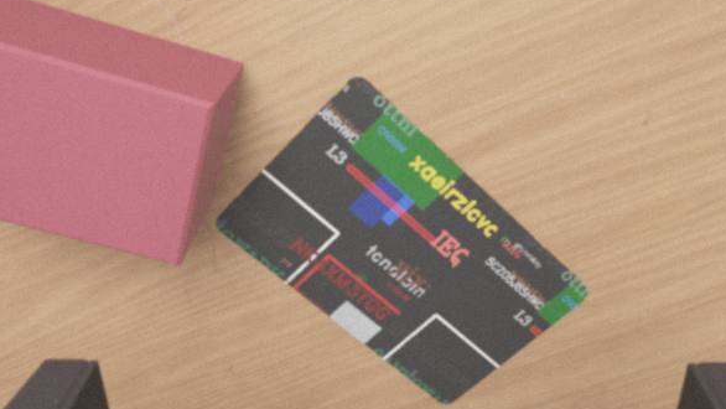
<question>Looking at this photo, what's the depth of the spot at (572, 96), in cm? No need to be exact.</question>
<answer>16 cm</answer>
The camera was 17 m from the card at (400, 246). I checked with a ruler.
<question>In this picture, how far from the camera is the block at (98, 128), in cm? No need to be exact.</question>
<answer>13 cm</answer>
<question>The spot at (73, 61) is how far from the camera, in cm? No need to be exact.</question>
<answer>12 cm</answer>
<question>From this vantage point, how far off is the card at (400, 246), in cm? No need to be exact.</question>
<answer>17 m can't be right. It looks like about 17 cm.</answer>
